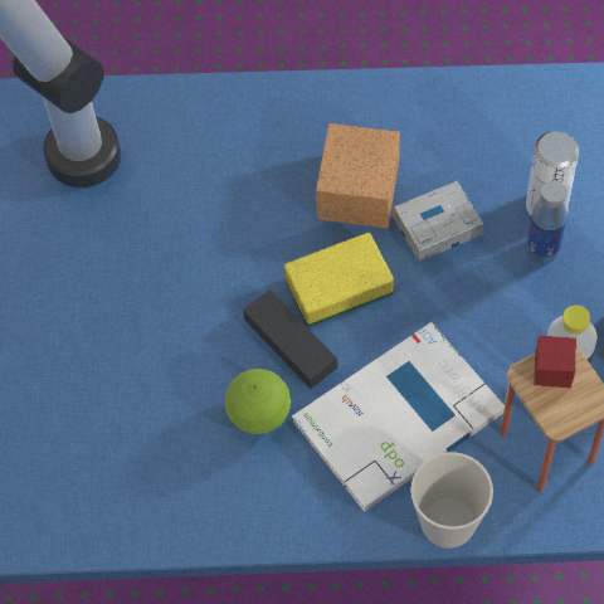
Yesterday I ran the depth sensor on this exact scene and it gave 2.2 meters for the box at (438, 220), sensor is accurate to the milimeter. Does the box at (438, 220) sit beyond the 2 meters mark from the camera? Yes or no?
Yes
